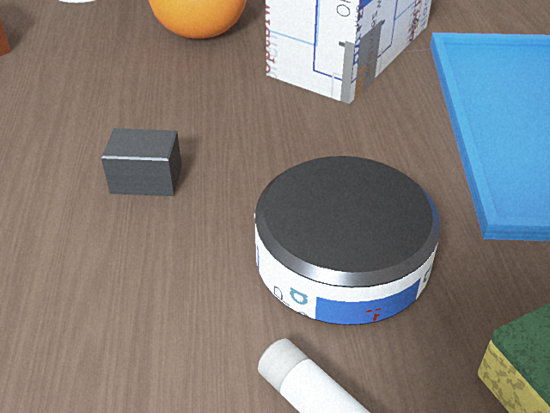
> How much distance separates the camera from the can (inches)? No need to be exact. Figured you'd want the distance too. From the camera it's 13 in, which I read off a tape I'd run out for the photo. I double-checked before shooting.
You said it's 13 in.
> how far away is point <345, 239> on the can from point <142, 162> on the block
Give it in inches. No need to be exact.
It comes to 6 in.
